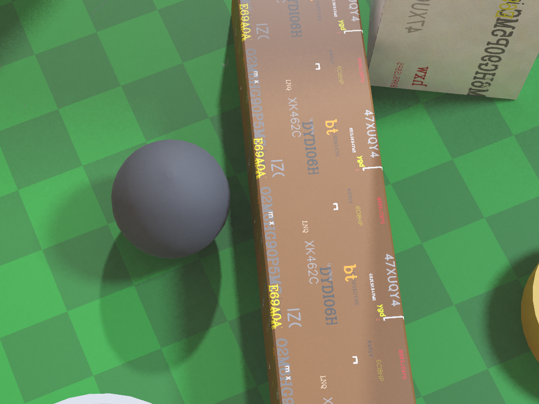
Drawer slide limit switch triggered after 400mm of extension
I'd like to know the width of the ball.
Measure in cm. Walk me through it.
Depth ≈ 48.7 cm
Endpoints: (128, 240), (212, 156)
Apparent size = √((212 - 128)² + (240 - 156)²) = 119 px
Focal length ≈ 1380 px
Actual size = depth · apparent size / focal length = 48.7 · 119 / 1380 = 4.2 cm
